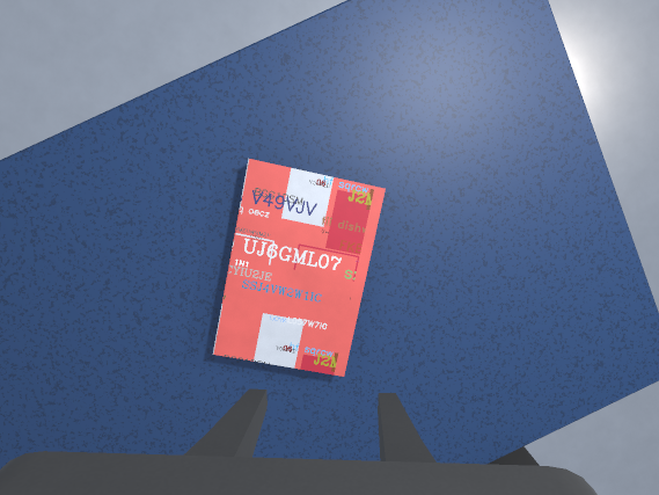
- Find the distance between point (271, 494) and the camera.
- The camera is 8 cm from point (271, 494).
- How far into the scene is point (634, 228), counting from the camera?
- Close to 117 cm.
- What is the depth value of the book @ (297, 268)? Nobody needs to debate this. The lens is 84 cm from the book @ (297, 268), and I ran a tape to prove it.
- The stated value is 84 cm.
